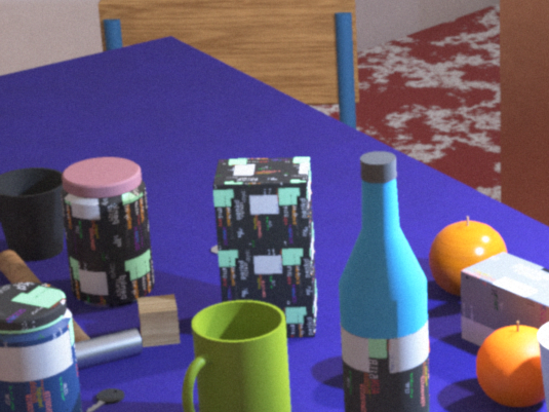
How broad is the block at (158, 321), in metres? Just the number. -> 0.04
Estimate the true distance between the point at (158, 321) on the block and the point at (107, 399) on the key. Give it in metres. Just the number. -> 0.13
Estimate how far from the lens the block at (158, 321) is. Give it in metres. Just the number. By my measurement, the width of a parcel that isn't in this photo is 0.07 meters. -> 2.03
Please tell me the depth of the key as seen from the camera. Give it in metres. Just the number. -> 1.94
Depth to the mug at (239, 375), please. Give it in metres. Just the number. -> 1.81
